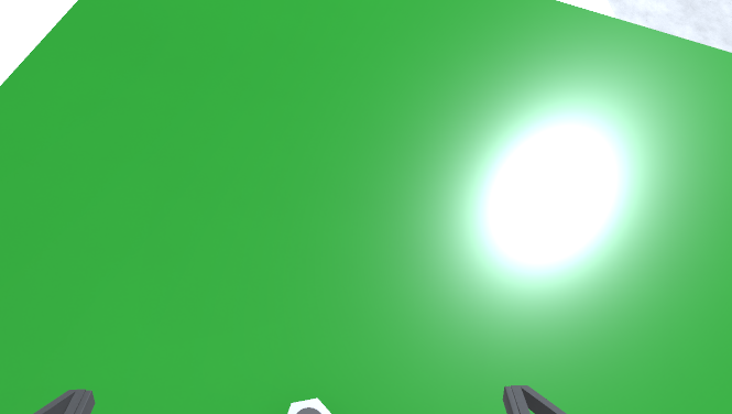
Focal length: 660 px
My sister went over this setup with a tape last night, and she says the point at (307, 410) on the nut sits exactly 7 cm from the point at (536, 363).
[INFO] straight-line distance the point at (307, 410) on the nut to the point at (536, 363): 7 cm.
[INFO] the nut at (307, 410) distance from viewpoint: 18 cm.
